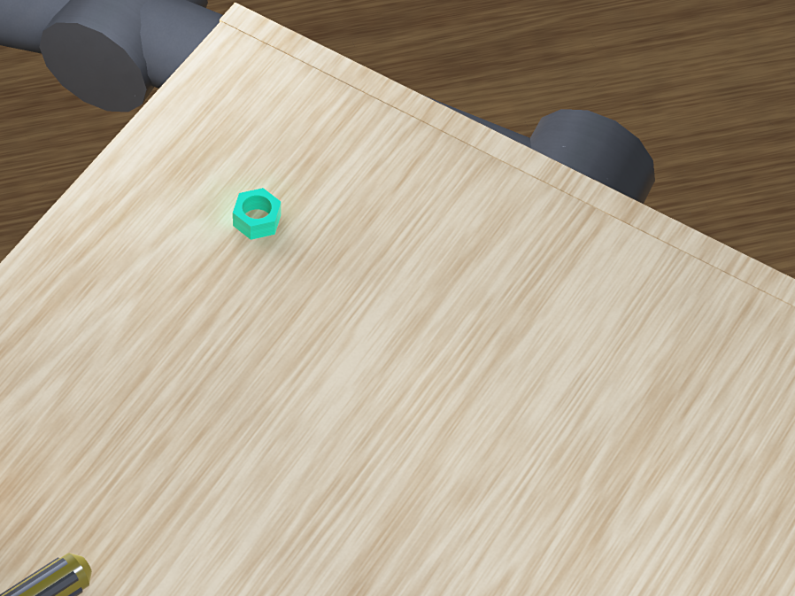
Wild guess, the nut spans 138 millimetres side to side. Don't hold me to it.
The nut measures 14 millimetres across.
